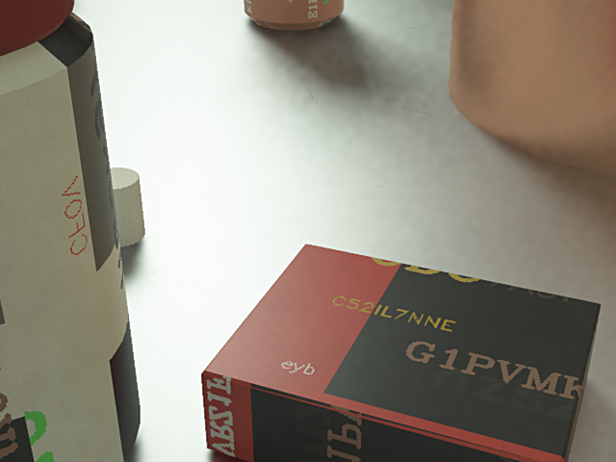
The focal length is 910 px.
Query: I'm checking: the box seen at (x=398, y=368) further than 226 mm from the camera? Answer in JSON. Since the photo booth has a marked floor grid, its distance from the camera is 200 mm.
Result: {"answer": false}
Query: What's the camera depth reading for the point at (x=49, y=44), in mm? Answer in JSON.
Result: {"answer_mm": 154}
